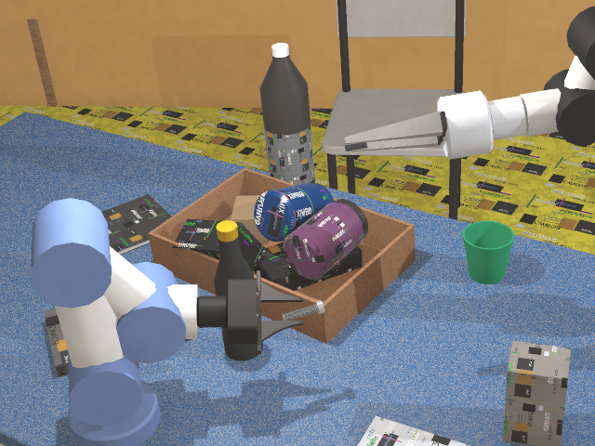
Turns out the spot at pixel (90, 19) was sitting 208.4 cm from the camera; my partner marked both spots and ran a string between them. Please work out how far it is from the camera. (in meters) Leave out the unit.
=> 2.084
